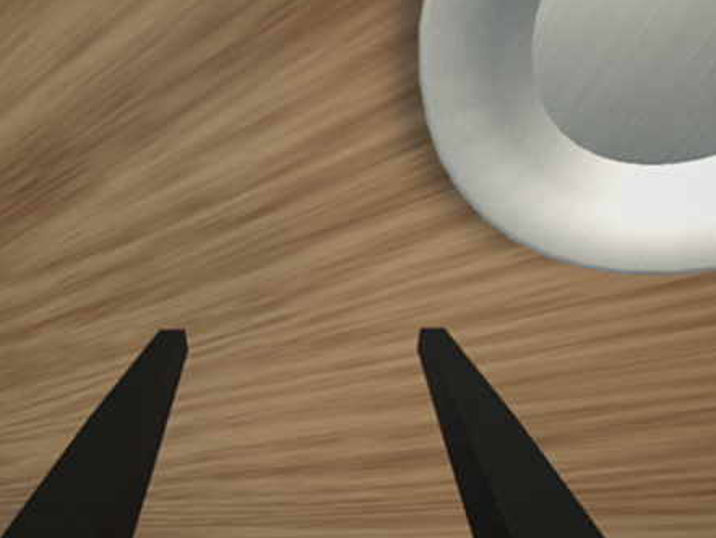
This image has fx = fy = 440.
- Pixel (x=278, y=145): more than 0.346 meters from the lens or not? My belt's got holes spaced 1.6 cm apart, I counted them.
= No.
